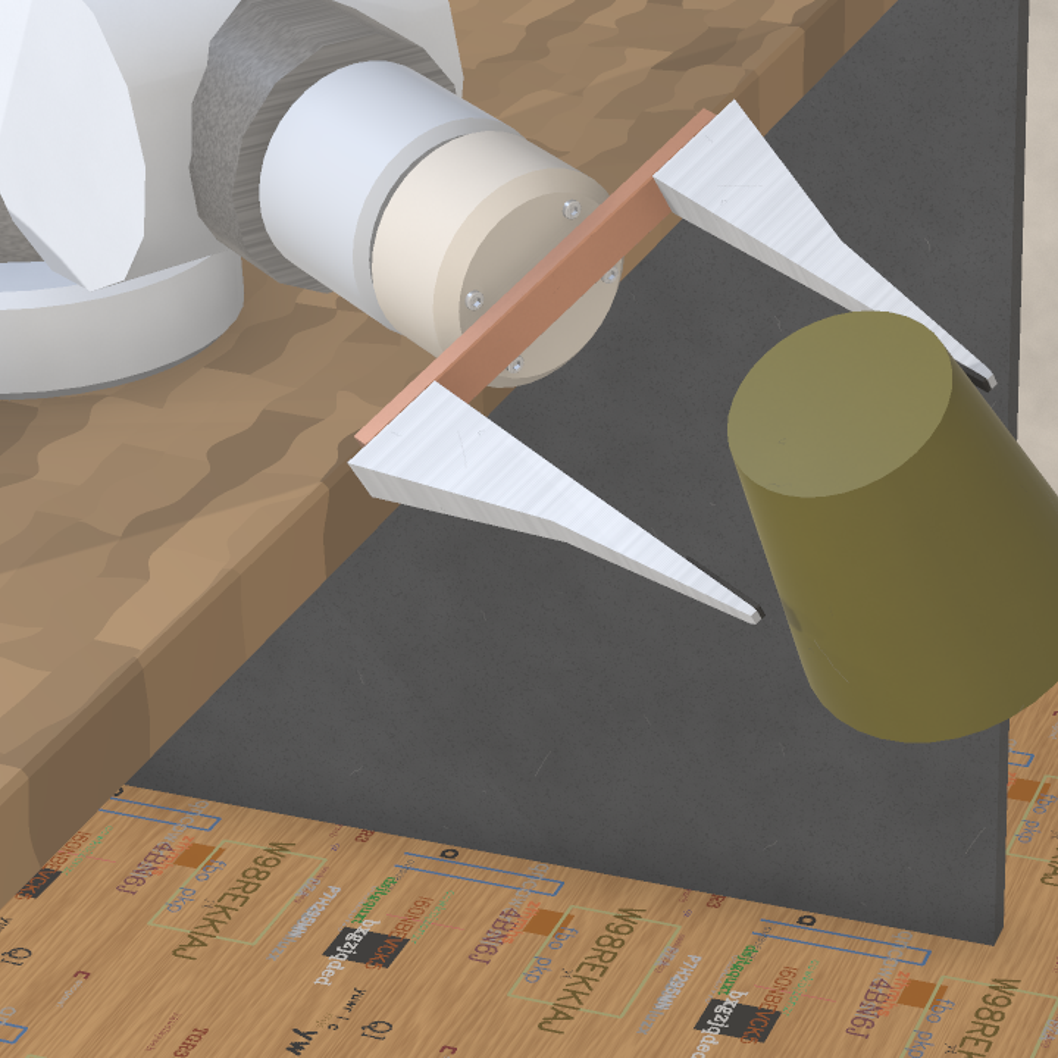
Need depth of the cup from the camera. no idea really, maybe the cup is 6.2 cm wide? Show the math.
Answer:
Physical span ≈ 6.4 cm
Edge pixels: (770, 569), (1041, 478)
Span in the image = sqrt((1041 - 770)^2 + (569 - 478)^2) = 286 px
Focal length ≈ 3240 px
Depth = focal length * physical span / span in the image = 3240 * 6.4 / 286 = 72.5 cm
